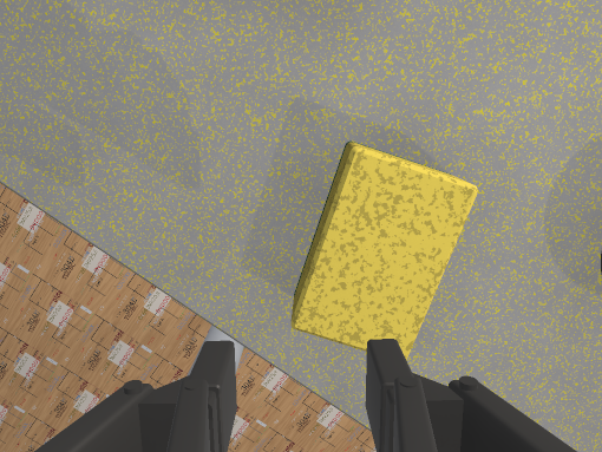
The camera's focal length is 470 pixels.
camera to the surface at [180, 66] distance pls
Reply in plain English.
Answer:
The camera depth at the surface at [180, 66] is 23.1 cm.
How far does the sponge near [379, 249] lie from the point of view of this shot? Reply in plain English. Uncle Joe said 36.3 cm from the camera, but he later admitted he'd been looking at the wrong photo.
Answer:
The distance between the lens and the sponge near [379, 249] is 20.8 cm.
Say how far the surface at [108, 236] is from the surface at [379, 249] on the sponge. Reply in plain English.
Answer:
The Euclidean distance from the surface at [379, 249] on the sponge to the surface at [108, 236] measures 14.5 cm.
